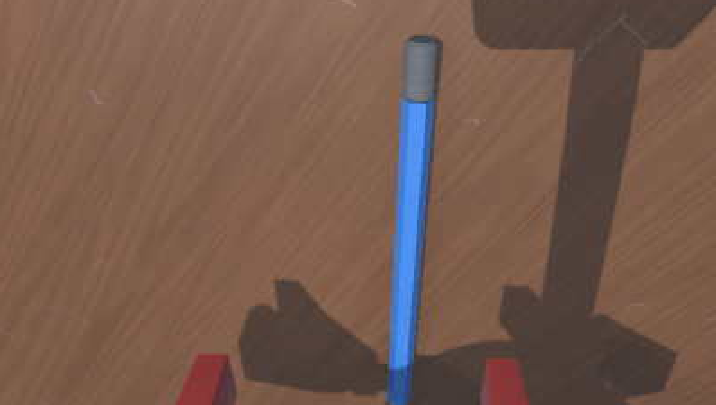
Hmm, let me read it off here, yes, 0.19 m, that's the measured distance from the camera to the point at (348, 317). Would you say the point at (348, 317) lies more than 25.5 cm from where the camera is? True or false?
false
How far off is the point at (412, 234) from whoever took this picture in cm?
16.1 cm
